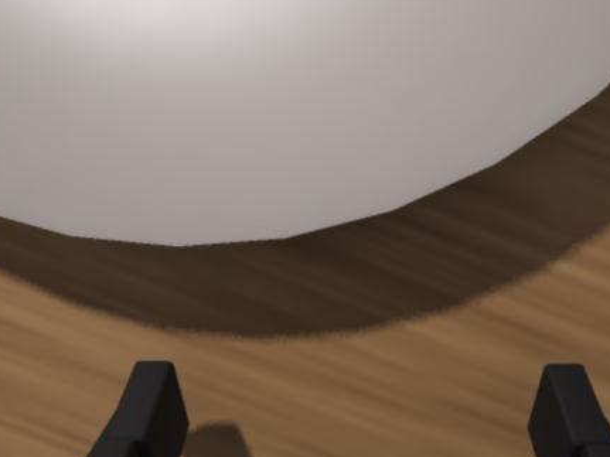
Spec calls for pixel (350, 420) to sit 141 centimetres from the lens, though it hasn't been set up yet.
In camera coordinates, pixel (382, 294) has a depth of 12 centimetres.
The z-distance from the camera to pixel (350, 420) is 13 centimetres.
